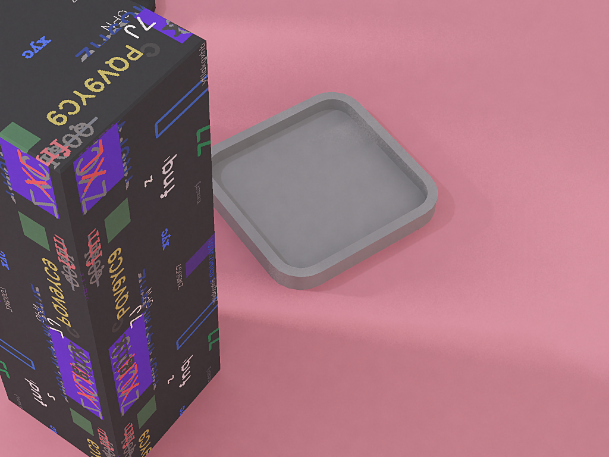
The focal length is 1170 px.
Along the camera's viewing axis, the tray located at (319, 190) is 594mm out.
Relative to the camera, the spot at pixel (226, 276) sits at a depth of 564mm.
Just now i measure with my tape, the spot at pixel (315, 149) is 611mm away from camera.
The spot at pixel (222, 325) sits 548mm from the camera.
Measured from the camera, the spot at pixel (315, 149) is 611mm away.
